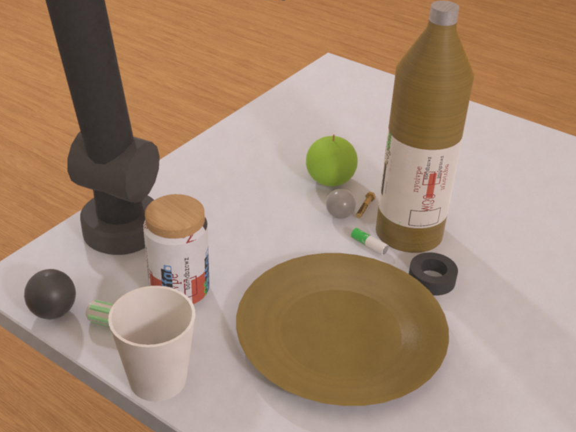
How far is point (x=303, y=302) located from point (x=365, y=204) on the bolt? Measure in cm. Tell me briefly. ~20.7 cm
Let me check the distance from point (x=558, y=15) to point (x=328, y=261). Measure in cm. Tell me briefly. Looks like 270.7 cm.
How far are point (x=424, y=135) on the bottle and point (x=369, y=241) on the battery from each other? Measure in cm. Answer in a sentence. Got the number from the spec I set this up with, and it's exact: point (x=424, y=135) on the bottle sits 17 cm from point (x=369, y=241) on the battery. I get 17 cm.
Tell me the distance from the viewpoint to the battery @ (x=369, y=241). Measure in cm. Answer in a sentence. The camera is 103.6 cm from the battery @ (x=369, y=241).
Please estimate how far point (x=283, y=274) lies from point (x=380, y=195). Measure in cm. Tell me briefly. 16.9 cm
